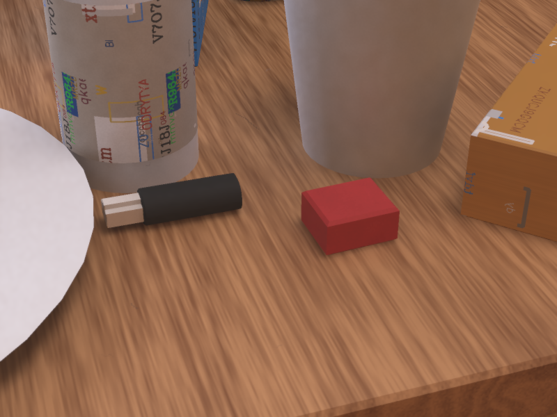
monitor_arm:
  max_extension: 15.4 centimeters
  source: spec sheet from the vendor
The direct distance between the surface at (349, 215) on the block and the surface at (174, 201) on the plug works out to 7.1 centimeters.
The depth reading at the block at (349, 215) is 37.8 centimeters.
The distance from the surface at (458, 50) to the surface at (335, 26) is 5.5 centimeters.
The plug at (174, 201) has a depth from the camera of 39.5 centimeters.
